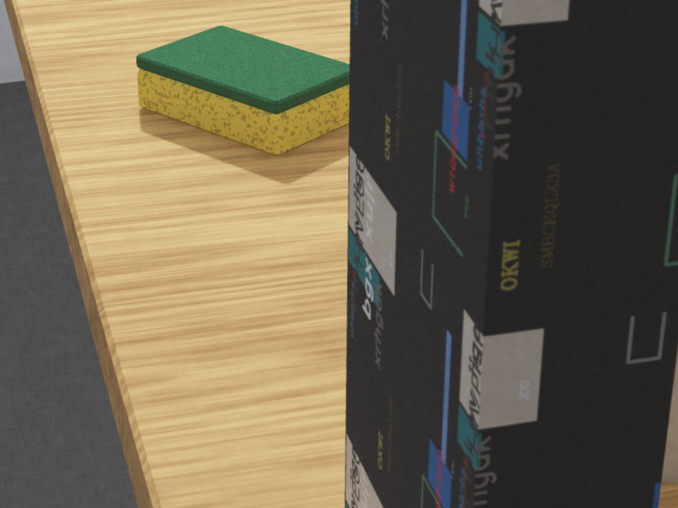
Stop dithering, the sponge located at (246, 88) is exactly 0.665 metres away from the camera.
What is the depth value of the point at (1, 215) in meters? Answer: 2.551 metres
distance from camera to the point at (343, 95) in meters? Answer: 0.685 metres
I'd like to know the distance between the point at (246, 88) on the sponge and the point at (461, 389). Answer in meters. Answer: 0.371 metres
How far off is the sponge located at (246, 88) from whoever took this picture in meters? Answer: 0.665 metres
